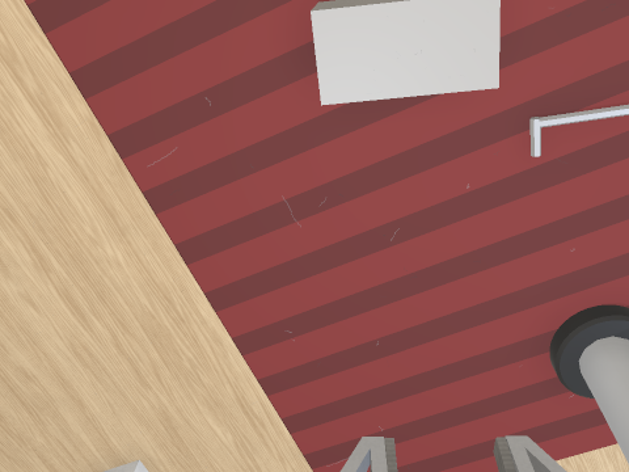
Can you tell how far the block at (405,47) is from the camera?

341mm

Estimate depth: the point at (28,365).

1363mm

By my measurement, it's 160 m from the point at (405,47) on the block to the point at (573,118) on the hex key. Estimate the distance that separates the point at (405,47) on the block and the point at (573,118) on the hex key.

About 164mm, going by the photo. Is 160 m a typo?

